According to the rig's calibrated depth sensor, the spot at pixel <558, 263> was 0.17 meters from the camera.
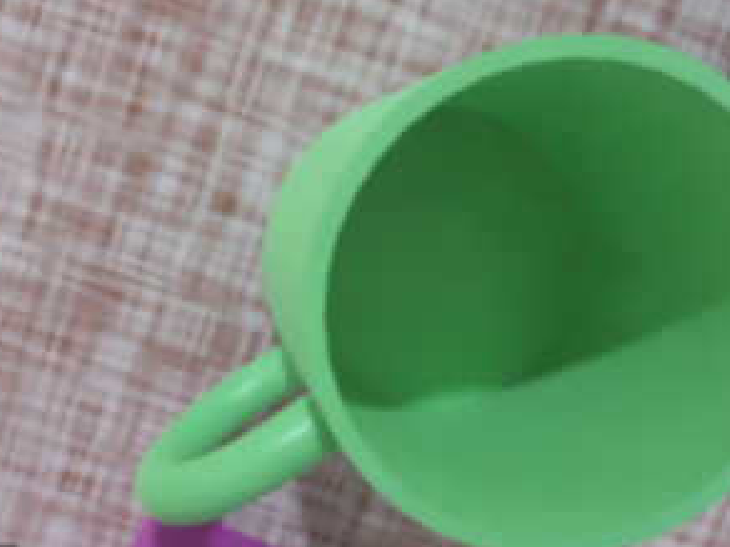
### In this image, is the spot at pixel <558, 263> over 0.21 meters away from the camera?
no

